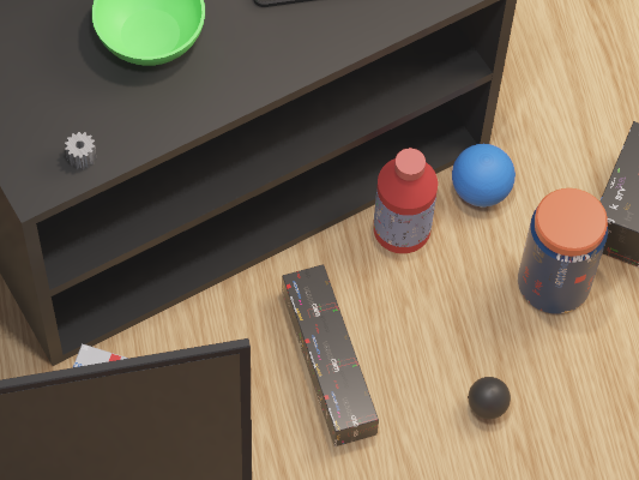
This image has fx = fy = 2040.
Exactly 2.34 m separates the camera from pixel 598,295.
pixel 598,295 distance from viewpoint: 2.34 m.
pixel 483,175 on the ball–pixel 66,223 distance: 0.49 m.
